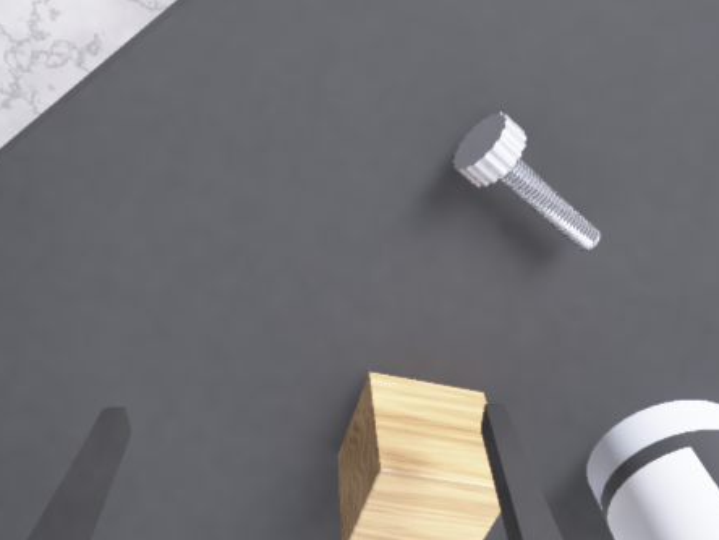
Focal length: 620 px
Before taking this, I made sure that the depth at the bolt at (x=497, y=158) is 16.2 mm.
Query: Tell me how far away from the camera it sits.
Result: I think there's been a mix-up: it looks like 16.2 cm, not 16.2 mm.
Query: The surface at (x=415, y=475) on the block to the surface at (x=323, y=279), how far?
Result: 6.7 cm.
